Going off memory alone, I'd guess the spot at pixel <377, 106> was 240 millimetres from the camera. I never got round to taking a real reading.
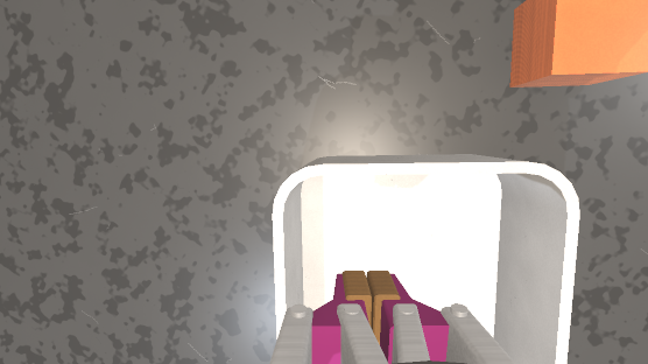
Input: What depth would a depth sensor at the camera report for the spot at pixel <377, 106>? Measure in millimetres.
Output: 191 millimetres.
